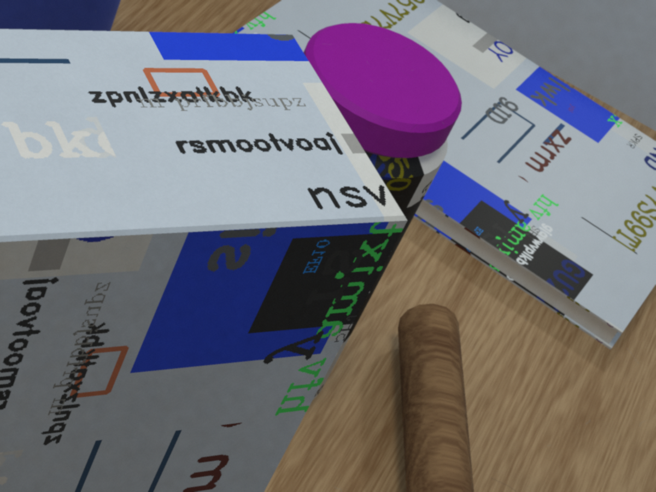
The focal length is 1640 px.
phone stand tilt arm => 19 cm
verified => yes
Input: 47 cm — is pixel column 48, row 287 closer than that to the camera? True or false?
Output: true
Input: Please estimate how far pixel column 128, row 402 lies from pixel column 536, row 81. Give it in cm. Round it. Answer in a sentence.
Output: It comes to 53 cm.
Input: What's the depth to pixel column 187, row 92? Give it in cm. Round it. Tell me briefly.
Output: Roughly 35 cm.
